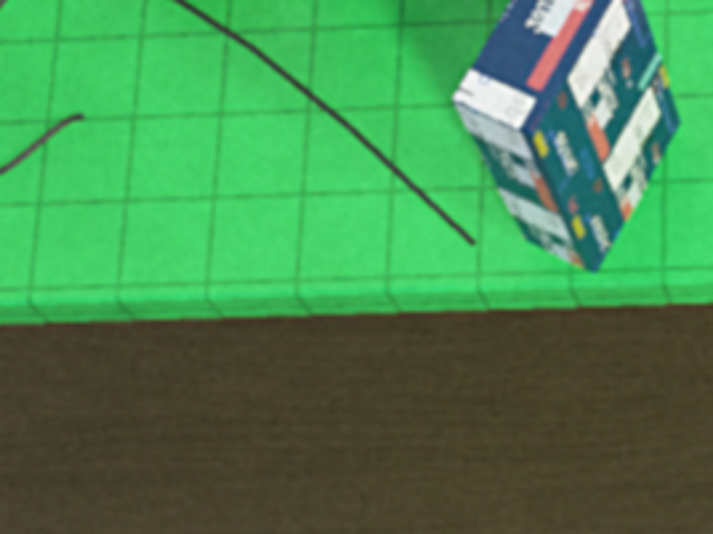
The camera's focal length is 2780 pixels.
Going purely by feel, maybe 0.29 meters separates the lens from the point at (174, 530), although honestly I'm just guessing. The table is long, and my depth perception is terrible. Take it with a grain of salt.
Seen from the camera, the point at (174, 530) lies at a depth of 2.26 meters.
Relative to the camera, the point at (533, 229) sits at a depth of 1.25 meters.
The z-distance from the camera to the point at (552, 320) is 2.24 meters.
